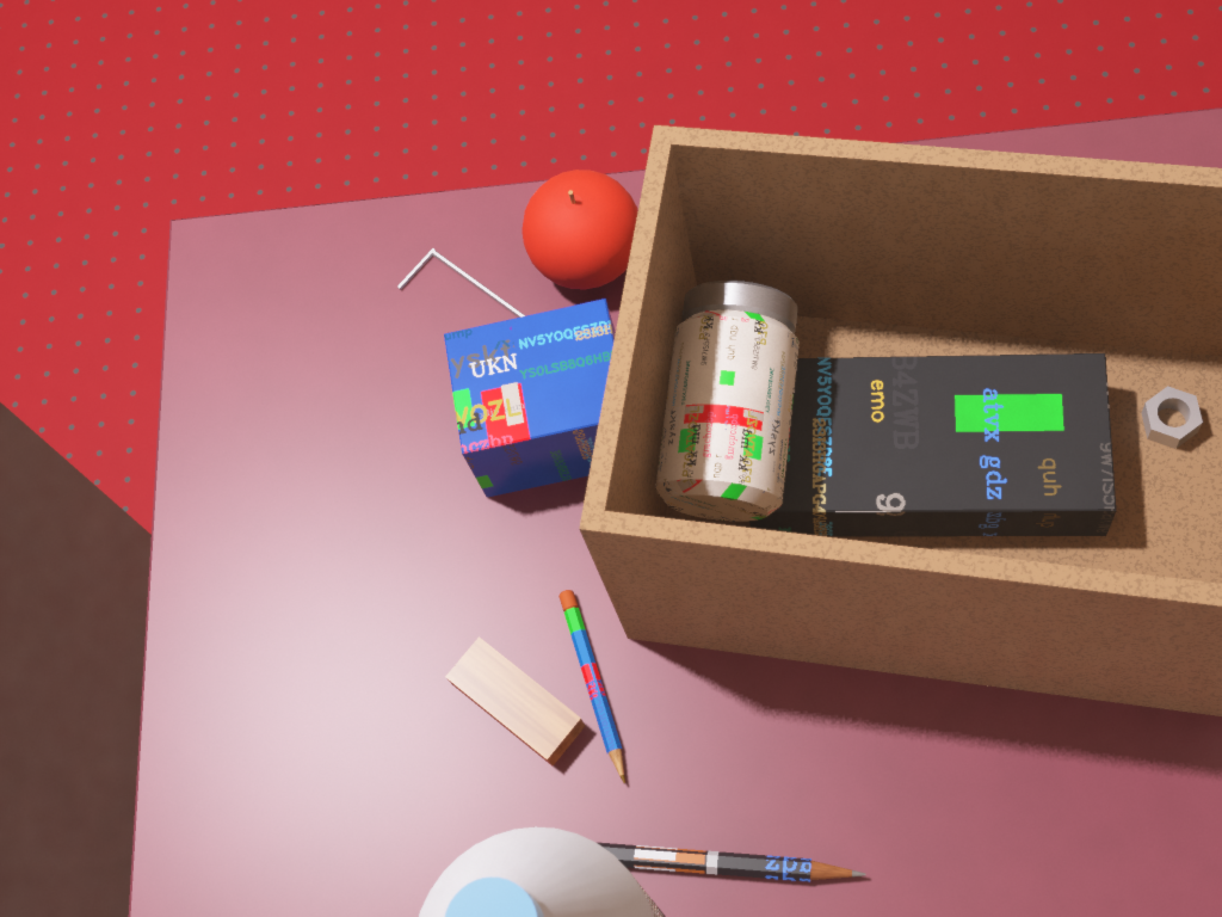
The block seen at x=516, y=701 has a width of 27 millimeters.
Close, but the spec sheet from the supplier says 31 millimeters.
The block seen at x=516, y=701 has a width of 31 millimeters.
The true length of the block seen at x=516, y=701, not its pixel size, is 83 millimeters.
